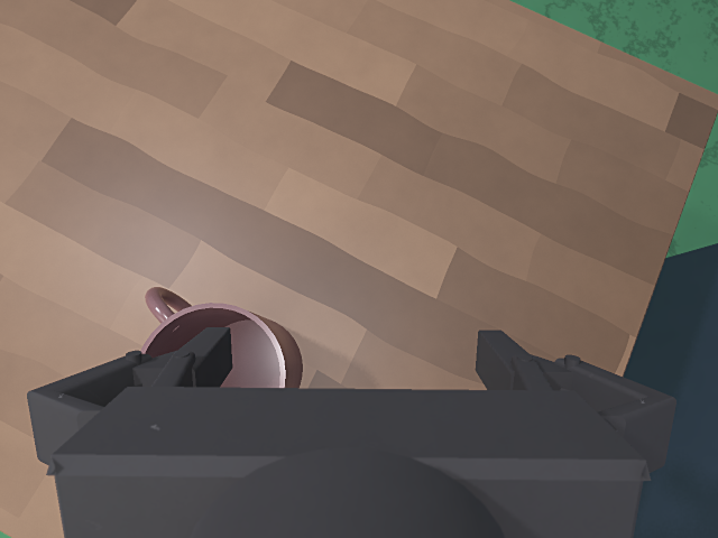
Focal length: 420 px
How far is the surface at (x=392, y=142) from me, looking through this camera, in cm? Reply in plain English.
In camera coordinates, the surface at (x=392, y=142) has a depth of 38.4 cm.
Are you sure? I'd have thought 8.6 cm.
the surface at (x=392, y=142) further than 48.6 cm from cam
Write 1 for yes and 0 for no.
0
